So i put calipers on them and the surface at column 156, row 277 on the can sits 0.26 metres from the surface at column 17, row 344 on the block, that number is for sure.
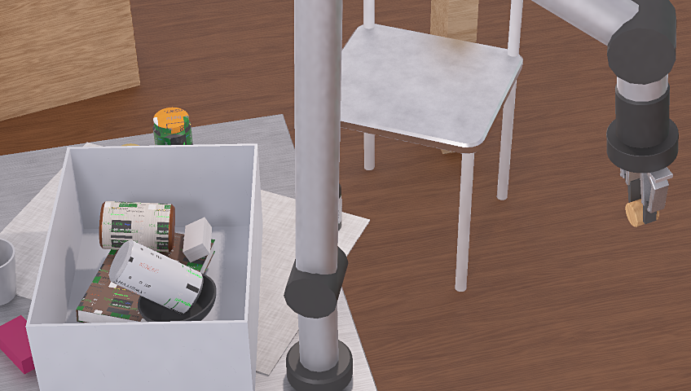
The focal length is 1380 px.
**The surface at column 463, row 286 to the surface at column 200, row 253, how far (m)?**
~1.42 metres

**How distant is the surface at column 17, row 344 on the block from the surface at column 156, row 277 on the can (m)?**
0.26 metres

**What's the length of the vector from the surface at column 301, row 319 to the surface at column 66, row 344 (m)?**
~0.33 metres

